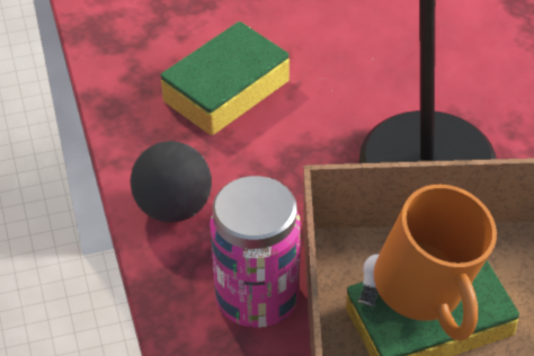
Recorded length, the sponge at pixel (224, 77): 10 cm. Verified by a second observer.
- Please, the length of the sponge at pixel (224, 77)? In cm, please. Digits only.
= 10
